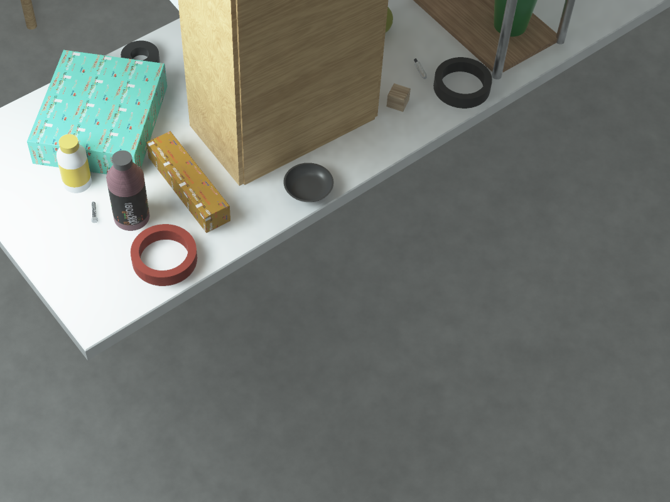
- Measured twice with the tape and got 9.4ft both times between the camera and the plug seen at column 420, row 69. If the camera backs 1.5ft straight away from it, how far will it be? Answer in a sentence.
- That comes to 10.9ft.
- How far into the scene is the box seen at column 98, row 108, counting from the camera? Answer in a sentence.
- That's 8.8ft.
